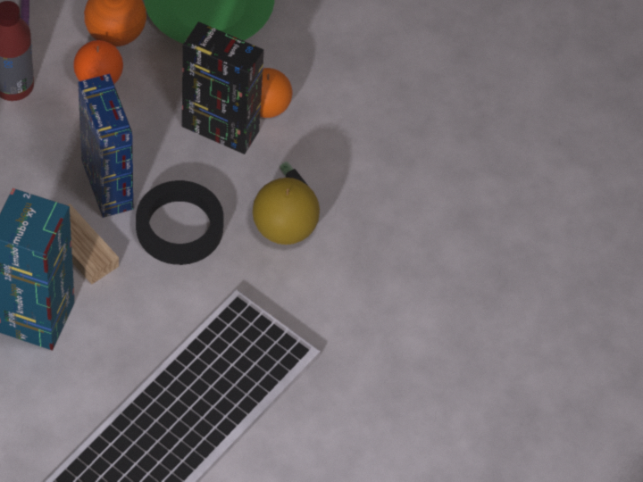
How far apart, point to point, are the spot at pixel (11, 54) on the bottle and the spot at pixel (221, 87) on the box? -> around 0.27 m
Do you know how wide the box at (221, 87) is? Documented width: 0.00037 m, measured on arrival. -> About 0.1 m, going by the photo. Is 0.00037 m a typo?
